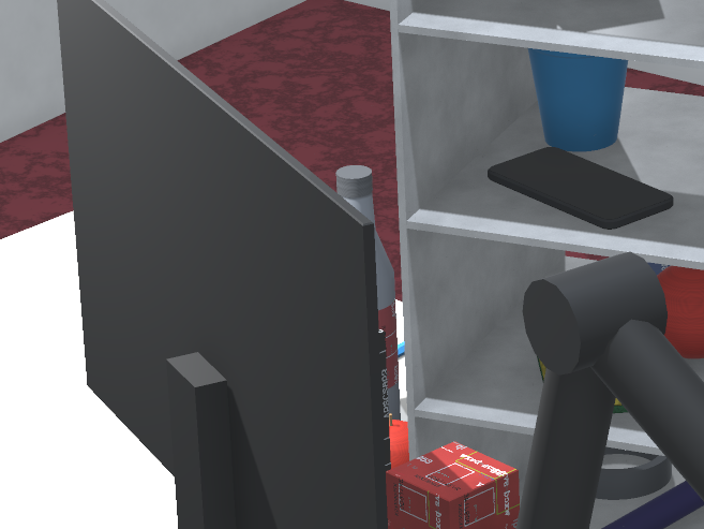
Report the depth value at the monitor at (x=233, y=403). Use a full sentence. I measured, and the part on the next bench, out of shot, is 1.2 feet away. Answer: Relative to the camera, the monitor at (x=233, y=403) sits at a depth of 9.9 feet.
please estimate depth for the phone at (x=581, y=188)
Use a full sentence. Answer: The z-distance from the camera to the phone at (x=581, y=188) is 10.4 feet.
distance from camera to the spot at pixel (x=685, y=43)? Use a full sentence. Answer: The camera sees the spot at pixel (x=685, y=43) at a depth of 9.9 feet.
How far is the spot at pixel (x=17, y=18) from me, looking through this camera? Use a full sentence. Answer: The spot at pixel (x=17, y=18) sits 21.6 feet from the camera.
